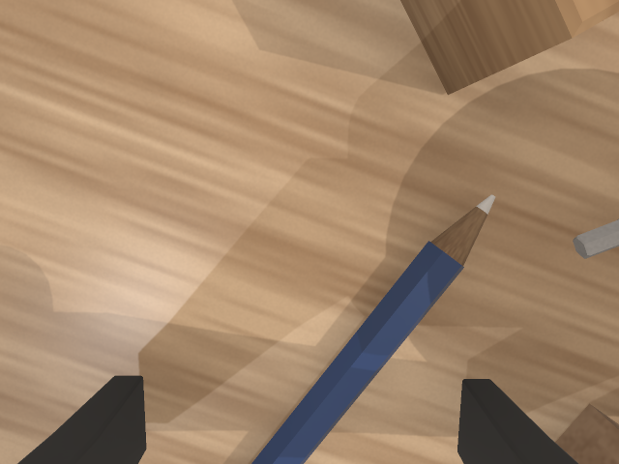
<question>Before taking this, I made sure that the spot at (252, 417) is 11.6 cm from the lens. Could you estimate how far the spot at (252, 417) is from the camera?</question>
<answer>11.6 cm.</answer>
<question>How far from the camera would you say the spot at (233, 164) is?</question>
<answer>10.5 cm.</answer>
